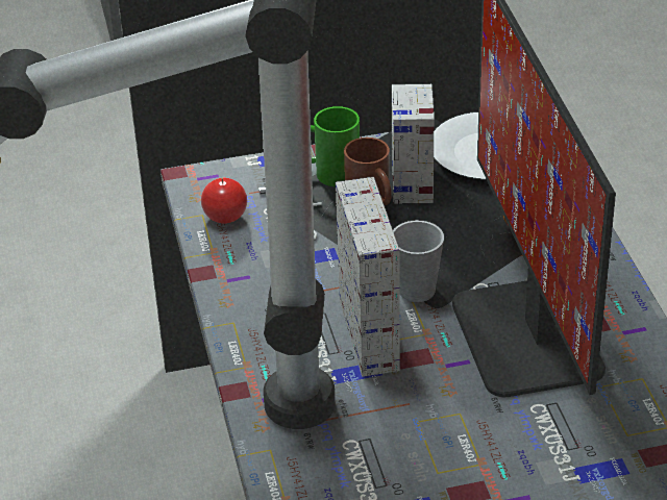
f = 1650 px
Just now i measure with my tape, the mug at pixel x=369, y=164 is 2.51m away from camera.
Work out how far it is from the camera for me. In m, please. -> 2.51m
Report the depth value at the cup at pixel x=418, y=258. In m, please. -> 2.33m
